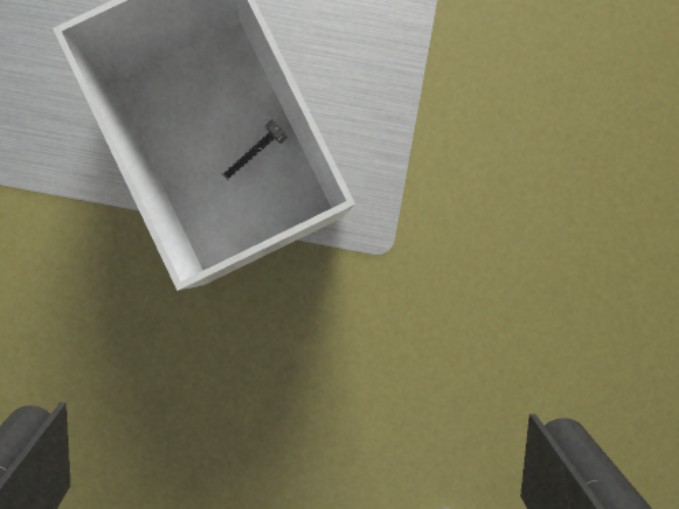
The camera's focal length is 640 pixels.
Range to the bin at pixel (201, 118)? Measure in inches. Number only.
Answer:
14.9
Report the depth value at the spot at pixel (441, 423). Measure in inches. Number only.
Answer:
15.3
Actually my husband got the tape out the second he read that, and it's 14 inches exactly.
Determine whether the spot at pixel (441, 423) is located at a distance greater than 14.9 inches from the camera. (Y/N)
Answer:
N
